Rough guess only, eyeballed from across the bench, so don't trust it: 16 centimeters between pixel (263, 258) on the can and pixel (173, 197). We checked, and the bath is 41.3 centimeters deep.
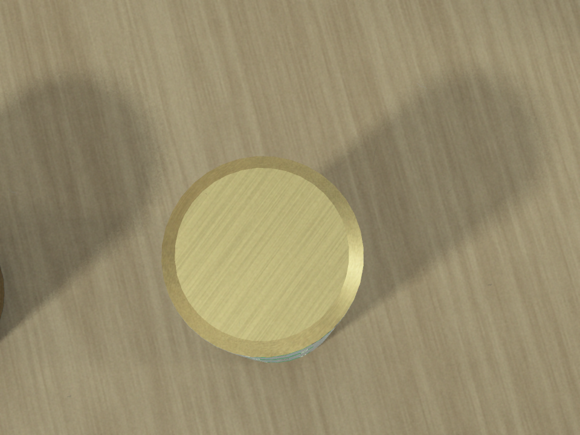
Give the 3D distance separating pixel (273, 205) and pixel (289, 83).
15.2 centimeters

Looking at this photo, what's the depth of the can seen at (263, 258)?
26.2 centimeters

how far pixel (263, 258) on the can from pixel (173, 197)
14.5 centimeters

